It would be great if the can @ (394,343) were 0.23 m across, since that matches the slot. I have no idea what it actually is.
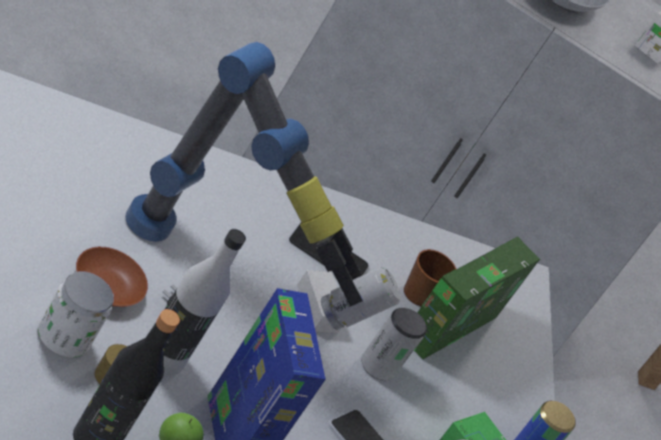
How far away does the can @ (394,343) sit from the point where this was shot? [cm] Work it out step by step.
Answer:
True span ≈ 6.3 cm
Edge pixels: (378, 332), (409, 354)
Span in the image = √((409 − 378)² + (354 − 332)²) = 38 px
Focal length ≈ 2460 px
Depth = focal length × true span / span in the image = 2460 × 6.3 / 38 = 407.8 cm
